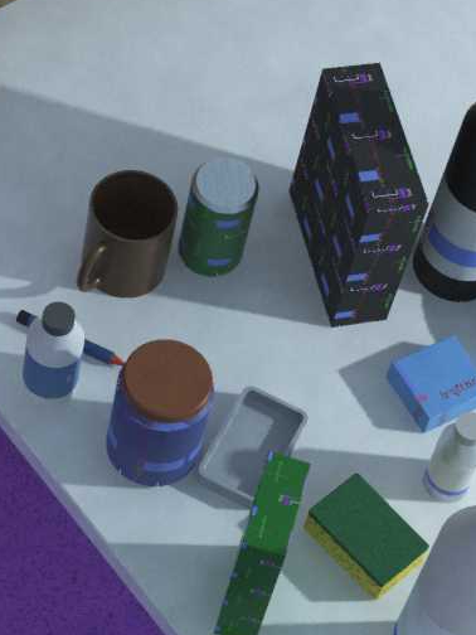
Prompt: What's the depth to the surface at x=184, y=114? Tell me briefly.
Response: Measured from the camera, the surface at x=184, y=114 is 7.8 ft away.

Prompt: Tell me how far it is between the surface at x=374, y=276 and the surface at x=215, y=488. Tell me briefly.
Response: The surface at x=374, y=276 and the surface at x=215, y=488 are 0.9 ft apart.

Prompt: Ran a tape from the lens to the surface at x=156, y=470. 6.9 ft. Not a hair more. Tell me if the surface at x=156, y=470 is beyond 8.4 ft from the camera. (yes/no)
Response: no

